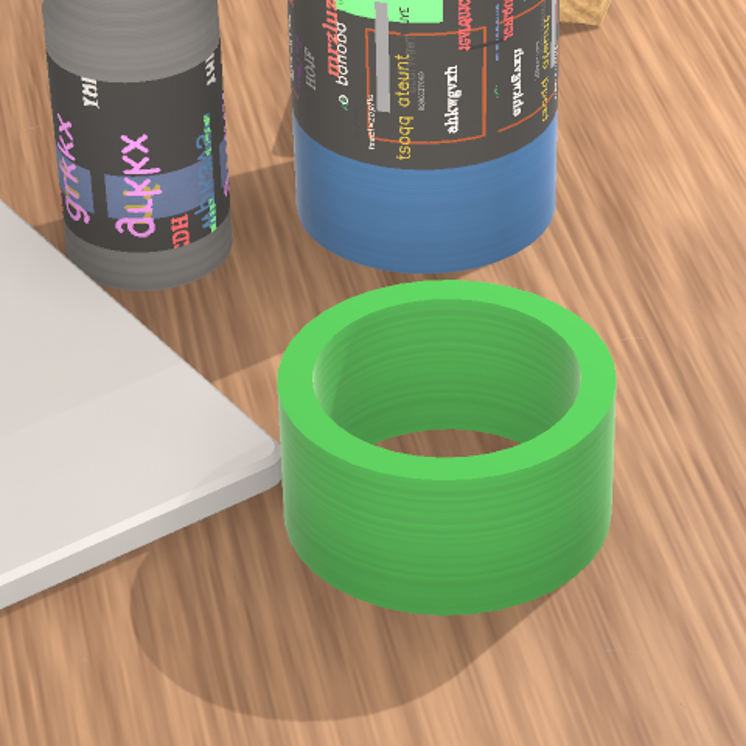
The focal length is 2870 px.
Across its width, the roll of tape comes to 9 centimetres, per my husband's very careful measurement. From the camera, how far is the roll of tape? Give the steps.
Real size ≈ 9.0 cm, as given
Edge pixels: (280, 447), (613, 447)
Size in pixels = 613 - 280 = 333 px
Depth = focal length · real size / size in pixels = 2870 · 9.0 / 333 = 77.6 cm
